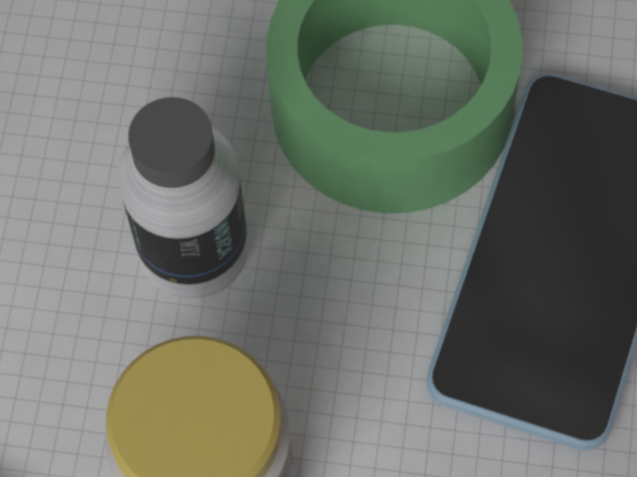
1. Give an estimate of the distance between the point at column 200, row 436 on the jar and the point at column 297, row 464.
11.3 centimetres
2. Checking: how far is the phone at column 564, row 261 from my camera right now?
73.2 centimetres
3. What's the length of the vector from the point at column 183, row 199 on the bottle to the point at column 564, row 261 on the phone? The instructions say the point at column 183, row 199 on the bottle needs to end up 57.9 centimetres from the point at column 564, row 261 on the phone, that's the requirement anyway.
16.1 centimetres
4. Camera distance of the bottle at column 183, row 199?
66.6 centimetres
